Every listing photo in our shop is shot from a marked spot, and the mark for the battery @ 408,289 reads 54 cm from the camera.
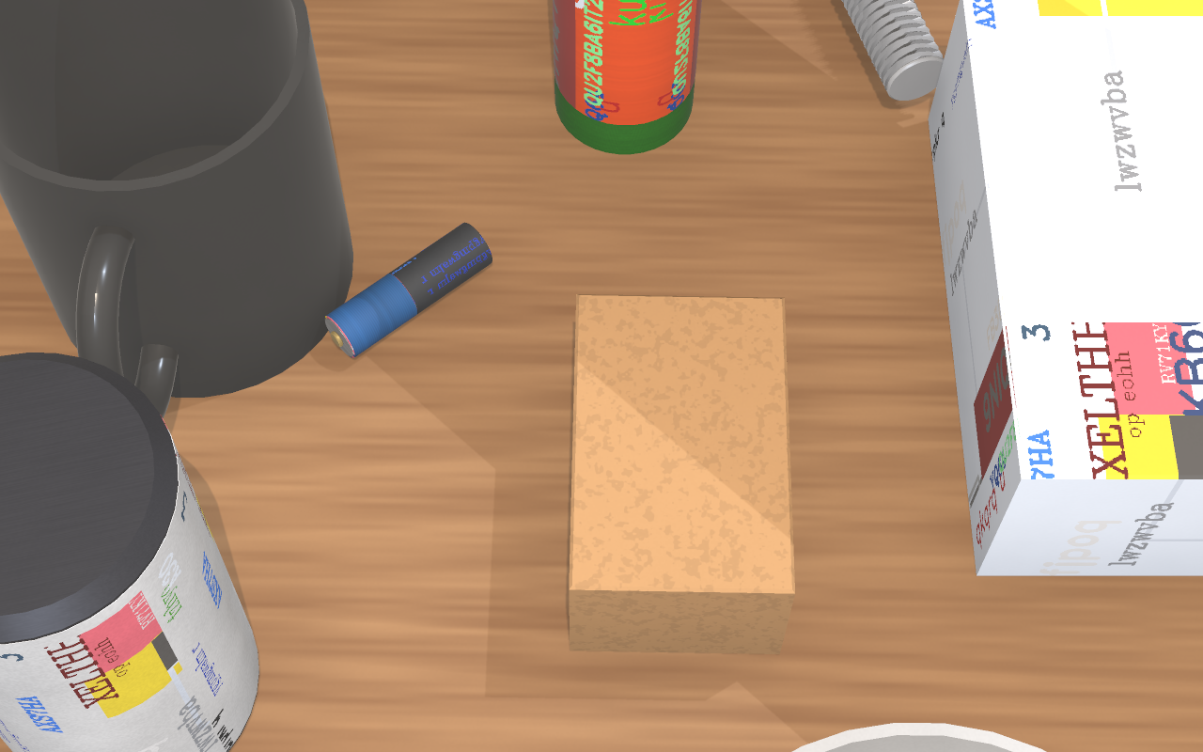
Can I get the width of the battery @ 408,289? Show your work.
Depth = 54.0 cm (your figure)
Edges: (395, 270), (422, 309)
Span in pixels = √((422 - 395)² + (309 - 270)²) = 47 px
Focal length ≈ 1910 px
Real span = depth × span in pixels / focal length = 54.0 × 47 / 1910 = 1.3 cm
